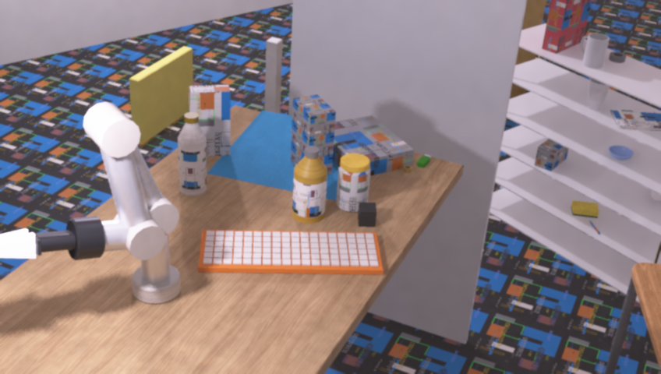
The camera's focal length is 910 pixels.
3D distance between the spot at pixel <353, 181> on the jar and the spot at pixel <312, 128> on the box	0.6 feet
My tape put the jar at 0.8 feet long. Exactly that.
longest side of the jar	0.8 feet
